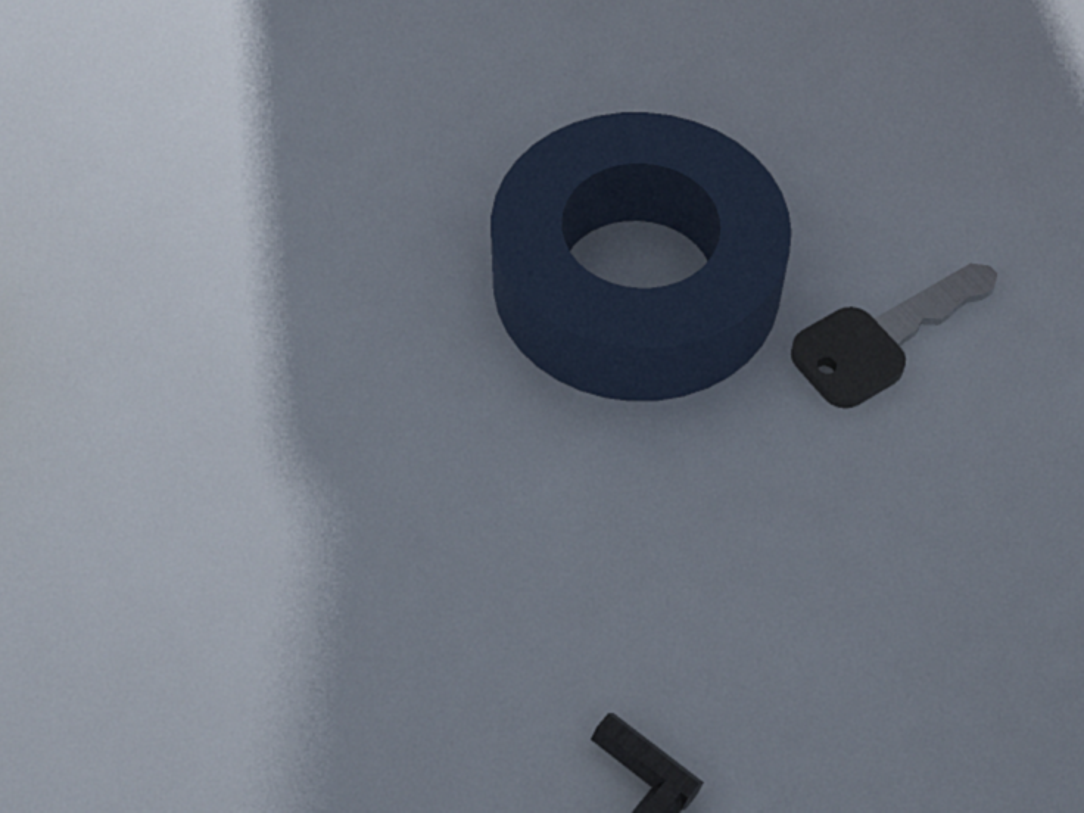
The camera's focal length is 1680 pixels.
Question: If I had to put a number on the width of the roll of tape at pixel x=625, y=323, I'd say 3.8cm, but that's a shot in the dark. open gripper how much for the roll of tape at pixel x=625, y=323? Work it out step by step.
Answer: Depth ≈ 33.2 cm
Edges: (492, 257), (788, 257)
Span in pixels = 788 - 492 = 296 px
Physical span = depth × span in pixels / focal length = 33.2 × 296 / 1680 = 5.8 cm
